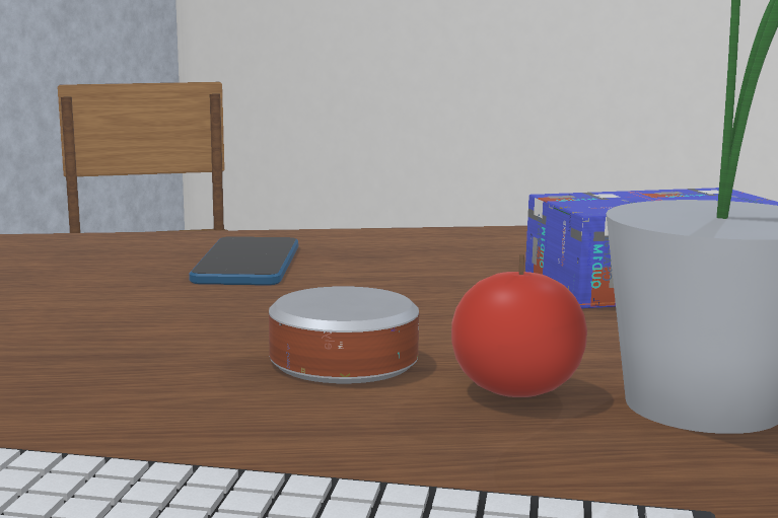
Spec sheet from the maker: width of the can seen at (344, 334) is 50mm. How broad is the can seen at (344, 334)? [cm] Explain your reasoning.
True size = 5.0 cm (as stated)
Answer: 5.0 cm
